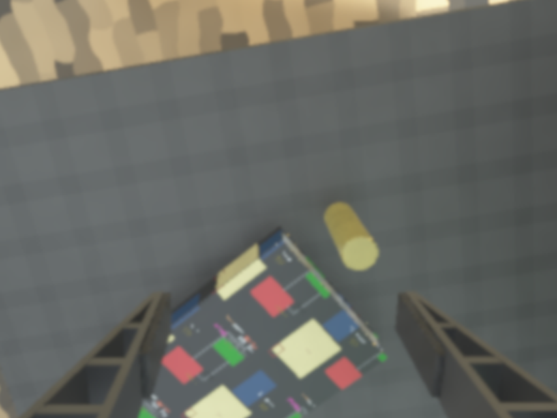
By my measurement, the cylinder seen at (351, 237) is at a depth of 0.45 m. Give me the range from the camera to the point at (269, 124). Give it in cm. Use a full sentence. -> The point at (269, 124) sits 50.8 centimeters from the camera.
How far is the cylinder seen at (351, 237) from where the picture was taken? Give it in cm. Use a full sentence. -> The distance between the lens and the cylinder seen at (351, 237) is 45 centimeters.
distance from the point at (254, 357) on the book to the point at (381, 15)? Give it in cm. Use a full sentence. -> The direct distance between the point at (254, 357) on the book and the point at (381, 15) works out to 127.7 centimeters.
